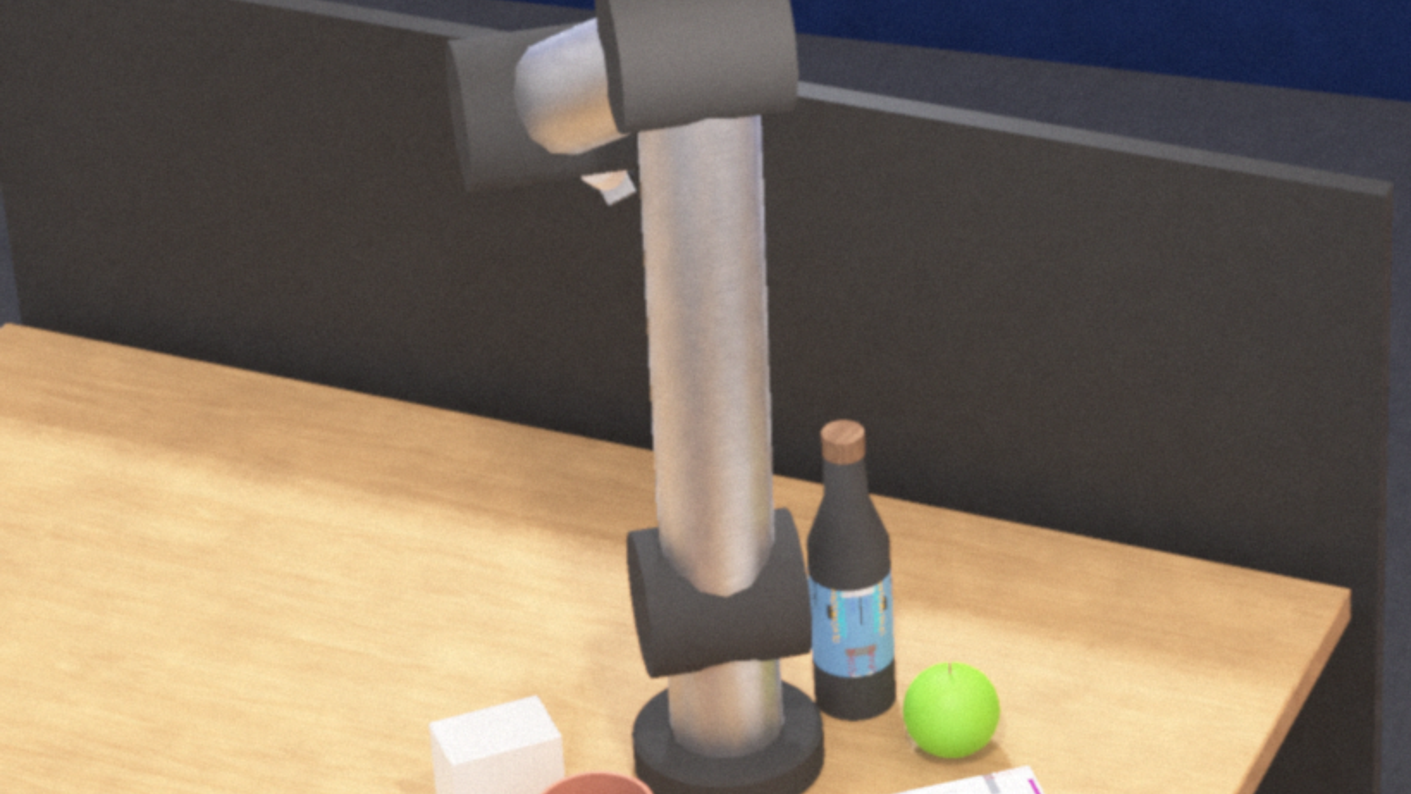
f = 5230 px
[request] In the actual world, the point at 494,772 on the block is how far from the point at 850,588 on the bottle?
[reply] 0.29 metres
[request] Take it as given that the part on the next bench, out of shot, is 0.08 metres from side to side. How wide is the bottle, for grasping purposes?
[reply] 0.06 metres
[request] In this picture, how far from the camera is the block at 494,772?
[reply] 3.64 metres
